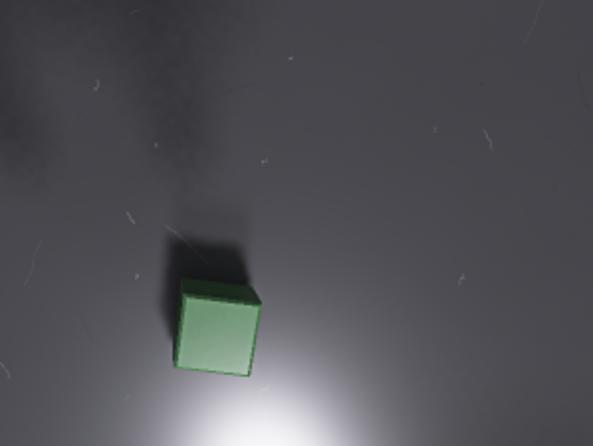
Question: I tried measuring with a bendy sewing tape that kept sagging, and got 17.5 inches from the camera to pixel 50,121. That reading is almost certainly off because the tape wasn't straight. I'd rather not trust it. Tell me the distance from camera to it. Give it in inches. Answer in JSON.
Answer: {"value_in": 8.3}

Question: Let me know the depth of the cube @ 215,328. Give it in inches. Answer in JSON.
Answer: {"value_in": 8.1}

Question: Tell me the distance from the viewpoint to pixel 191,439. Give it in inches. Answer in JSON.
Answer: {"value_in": 9.2}

